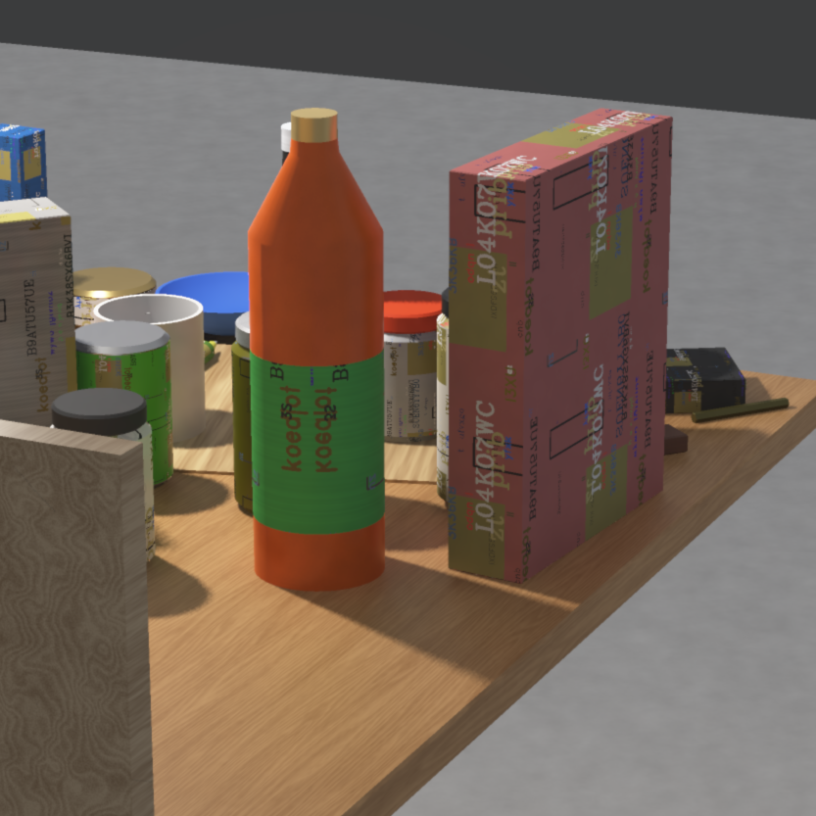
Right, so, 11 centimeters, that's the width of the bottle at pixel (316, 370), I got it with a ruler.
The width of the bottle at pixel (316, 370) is 11 centimeters.
